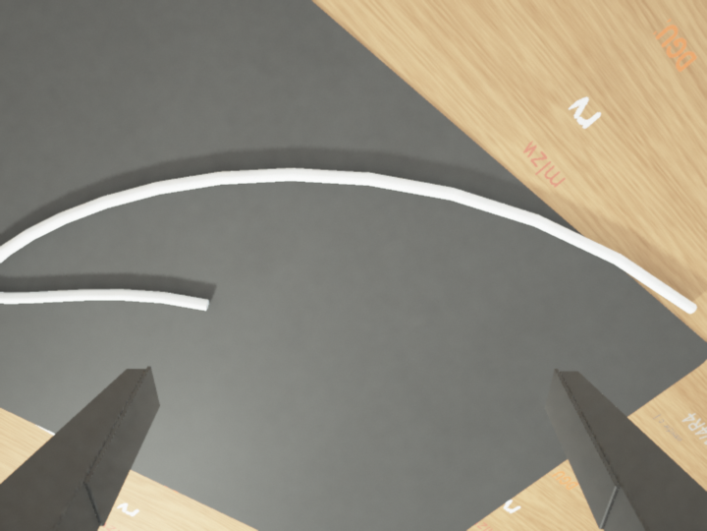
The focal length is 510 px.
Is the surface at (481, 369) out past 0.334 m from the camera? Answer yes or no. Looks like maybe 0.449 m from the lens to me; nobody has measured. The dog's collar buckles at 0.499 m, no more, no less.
no

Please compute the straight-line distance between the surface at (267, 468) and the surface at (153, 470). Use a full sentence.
The segment joining the surface at (267, 468) and the surface at (153, 470) has a length of 0.072 m.

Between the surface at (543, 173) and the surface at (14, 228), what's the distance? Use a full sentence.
The surface at (543, 173) and the surface at (14, 228) are 0.248 m apart.

